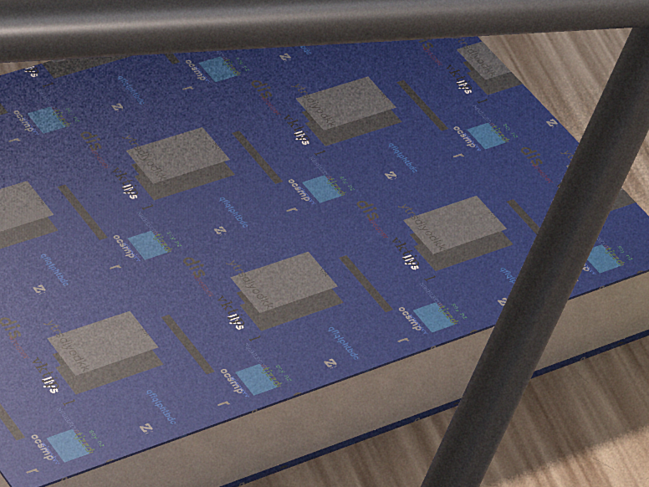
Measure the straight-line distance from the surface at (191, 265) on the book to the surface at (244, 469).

6.2 cm

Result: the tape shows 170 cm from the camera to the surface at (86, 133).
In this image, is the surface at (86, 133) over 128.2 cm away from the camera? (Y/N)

Y

